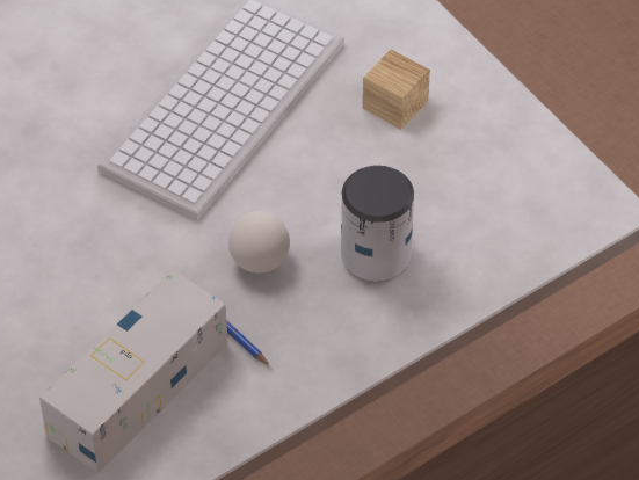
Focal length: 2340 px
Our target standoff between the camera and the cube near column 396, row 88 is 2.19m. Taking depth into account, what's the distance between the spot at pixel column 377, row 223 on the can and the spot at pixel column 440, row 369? Around 1.17m, point to point.
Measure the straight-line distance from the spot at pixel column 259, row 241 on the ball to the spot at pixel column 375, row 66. I'd say 0.28m.
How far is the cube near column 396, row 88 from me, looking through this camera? Approximately 2.55m.
